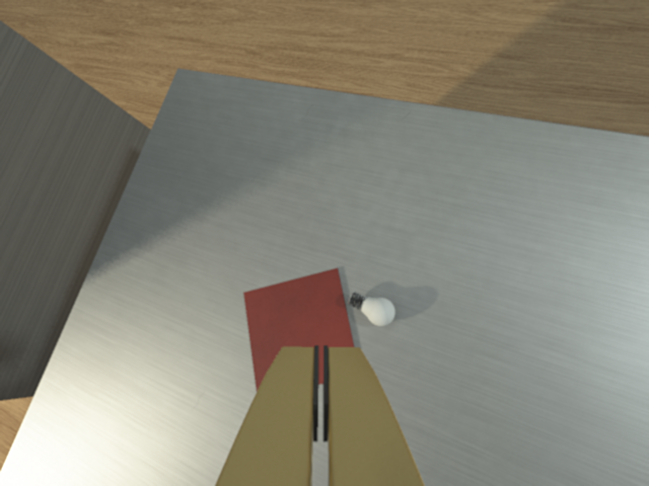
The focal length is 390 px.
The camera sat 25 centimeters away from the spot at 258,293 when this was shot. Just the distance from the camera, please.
25 centimeters.
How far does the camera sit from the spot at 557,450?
18.7 centimeters.
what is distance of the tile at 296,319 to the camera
23.8 centimeters.
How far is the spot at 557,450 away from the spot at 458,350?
6.1 centimeters.
